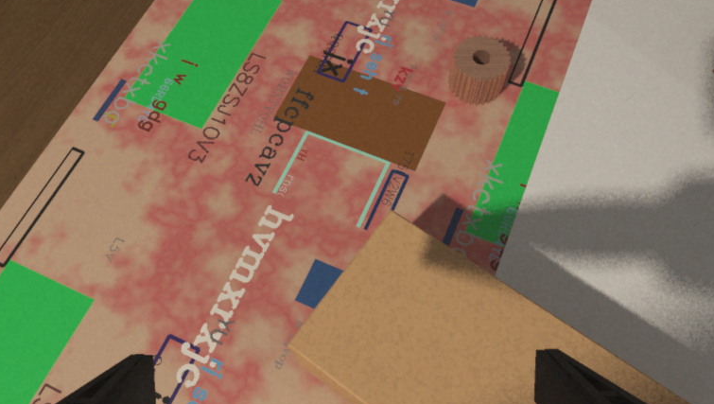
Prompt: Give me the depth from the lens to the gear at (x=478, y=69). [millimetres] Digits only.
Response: 305

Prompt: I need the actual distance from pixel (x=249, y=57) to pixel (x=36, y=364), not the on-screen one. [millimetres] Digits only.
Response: 187

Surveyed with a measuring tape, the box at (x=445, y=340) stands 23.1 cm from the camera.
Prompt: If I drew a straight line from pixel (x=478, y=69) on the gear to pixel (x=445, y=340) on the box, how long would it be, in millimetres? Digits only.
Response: 145

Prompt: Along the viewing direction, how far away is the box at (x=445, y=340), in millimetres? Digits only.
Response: 231

